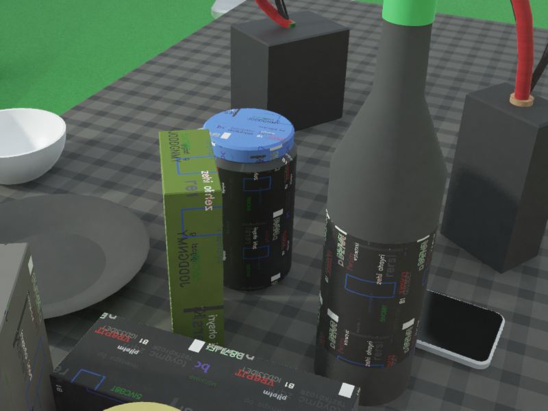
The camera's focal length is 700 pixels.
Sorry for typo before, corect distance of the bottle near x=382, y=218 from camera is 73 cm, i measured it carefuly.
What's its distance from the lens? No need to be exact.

73 cm

